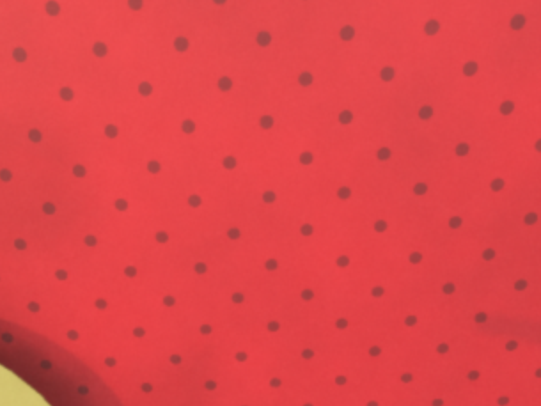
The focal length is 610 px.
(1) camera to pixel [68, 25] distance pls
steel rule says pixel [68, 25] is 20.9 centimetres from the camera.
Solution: 20.9 centimetres
